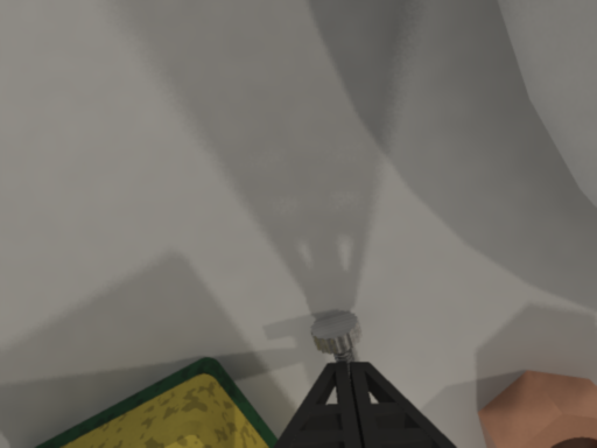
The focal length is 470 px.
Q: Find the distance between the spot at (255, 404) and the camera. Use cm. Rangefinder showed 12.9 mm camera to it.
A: That 12.9 mm doesn't fit this picture. I'd estimate 12.9 cm.
